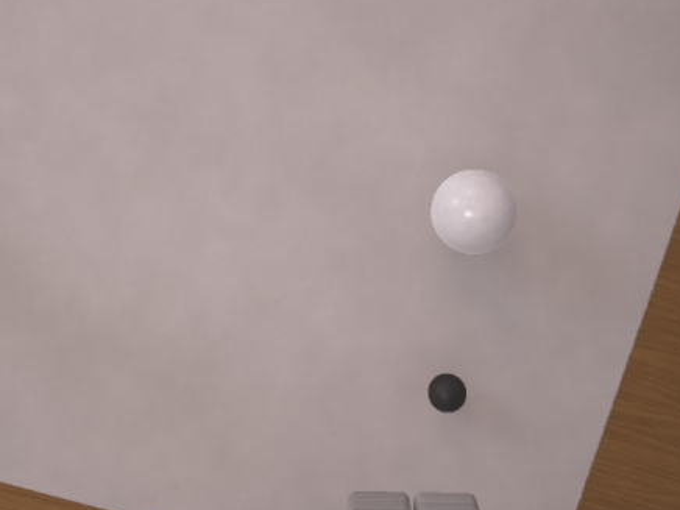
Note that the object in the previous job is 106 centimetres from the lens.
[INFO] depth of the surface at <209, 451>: 49 centimetres.
